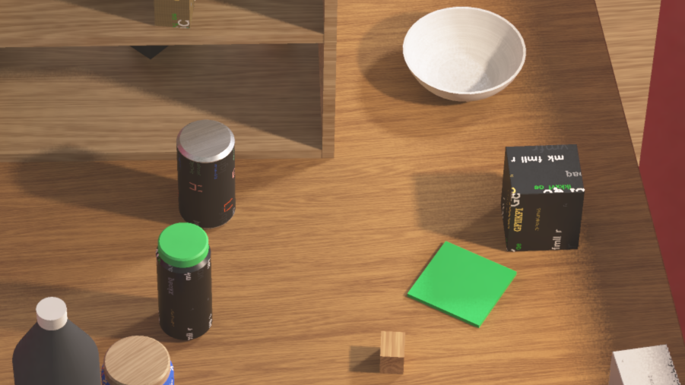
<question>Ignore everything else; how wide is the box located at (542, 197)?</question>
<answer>0.1m.</answer>
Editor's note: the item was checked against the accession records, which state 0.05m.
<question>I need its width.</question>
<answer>0.05m.</answer>
